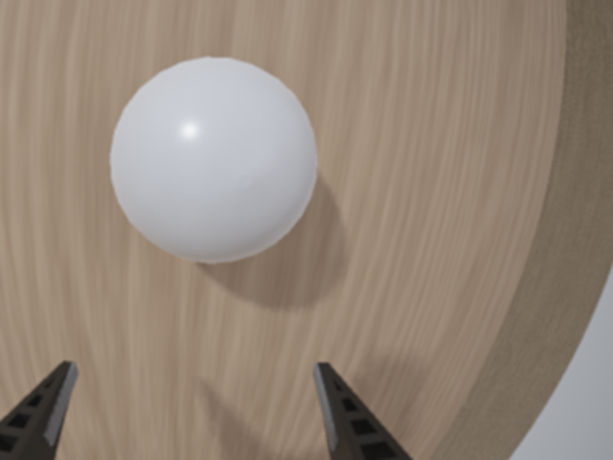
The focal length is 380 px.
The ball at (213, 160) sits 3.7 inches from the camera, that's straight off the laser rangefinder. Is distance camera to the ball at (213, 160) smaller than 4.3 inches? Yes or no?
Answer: Yes.
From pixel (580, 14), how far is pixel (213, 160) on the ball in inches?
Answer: 115.1 inches.
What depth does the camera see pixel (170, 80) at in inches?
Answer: 3.9 inches.
